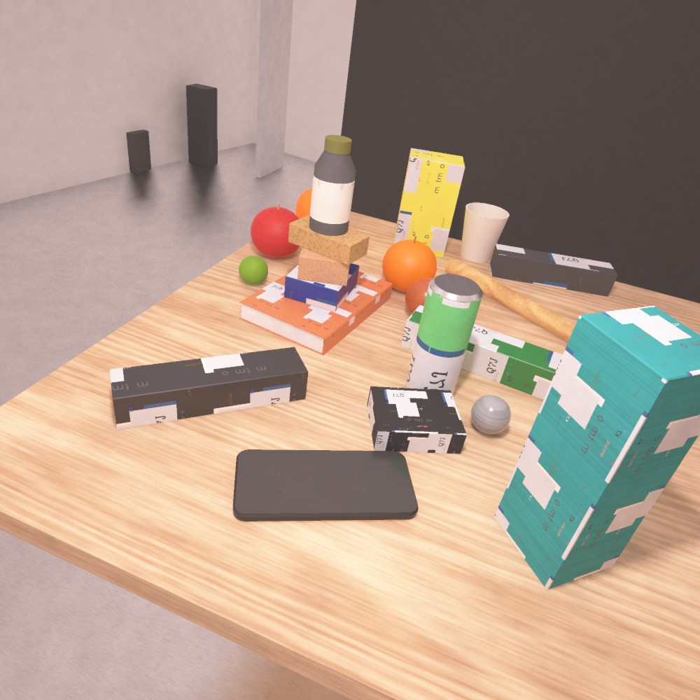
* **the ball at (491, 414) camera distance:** 0.539 metres
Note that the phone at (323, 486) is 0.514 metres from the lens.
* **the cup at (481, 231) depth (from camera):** 0.97 metres
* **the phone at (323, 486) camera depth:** 0.514 metres
